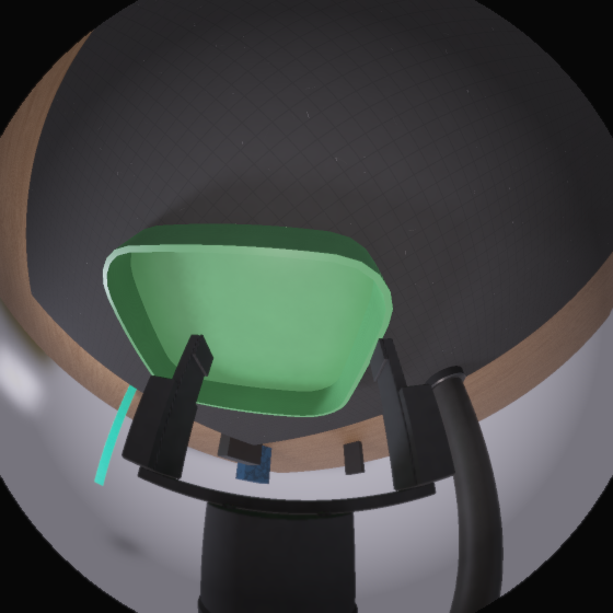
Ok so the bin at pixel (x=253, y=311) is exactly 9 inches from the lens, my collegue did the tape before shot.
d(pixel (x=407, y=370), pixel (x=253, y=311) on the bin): 9.8 inches
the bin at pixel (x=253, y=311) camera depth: 9 inches
